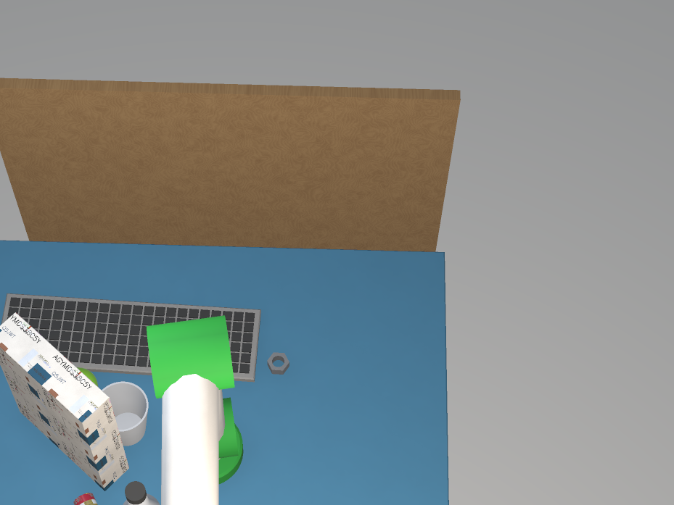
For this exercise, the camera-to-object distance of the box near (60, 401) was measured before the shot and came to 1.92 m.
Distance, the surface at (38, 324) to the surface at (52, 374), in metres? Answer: 0.32 m
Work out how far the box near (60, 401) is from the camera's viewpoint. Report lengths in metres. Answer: 1.92 m
